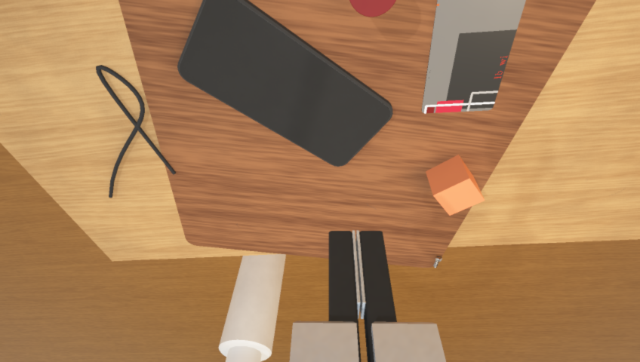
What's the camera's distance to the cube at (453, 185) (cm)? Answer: 26.3
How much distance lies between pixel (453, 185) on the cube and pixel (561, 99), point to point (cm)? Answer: 10.1
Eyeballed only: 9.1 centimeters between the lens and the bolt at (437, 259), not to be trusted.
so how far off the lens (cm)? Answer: 37.2
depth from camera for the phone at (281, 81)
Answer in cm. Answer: 23.4
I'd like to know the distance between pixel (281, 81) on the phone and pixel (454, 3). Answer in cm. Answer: 12.3
